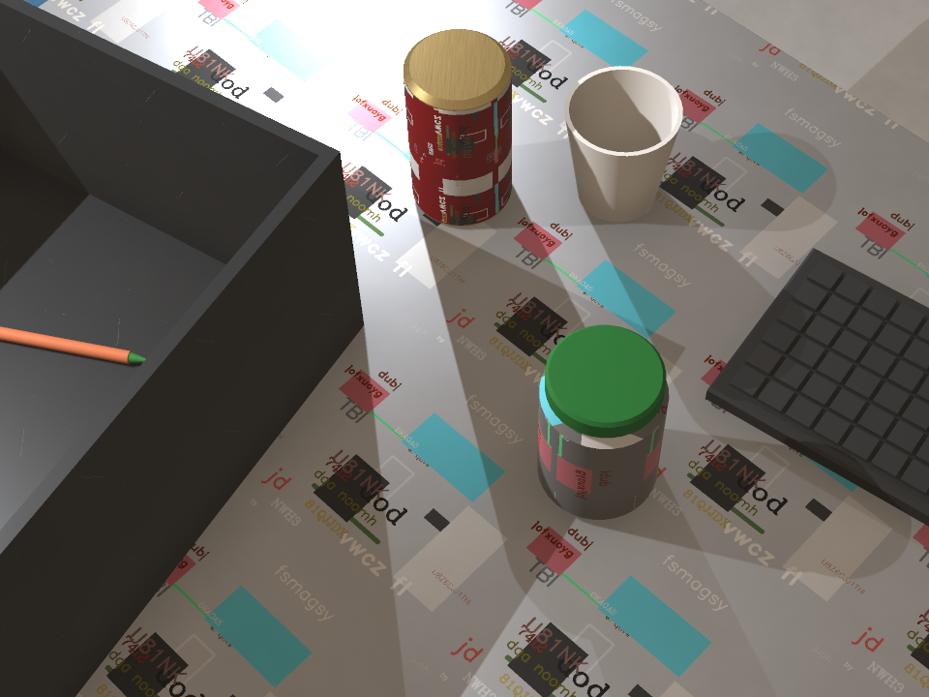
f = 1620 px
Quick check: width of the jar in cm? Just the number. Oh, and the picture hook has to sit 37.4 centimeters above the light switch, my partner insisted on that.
6.8
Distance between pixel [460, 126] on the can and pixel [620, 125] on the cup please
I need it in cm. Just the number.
13.7
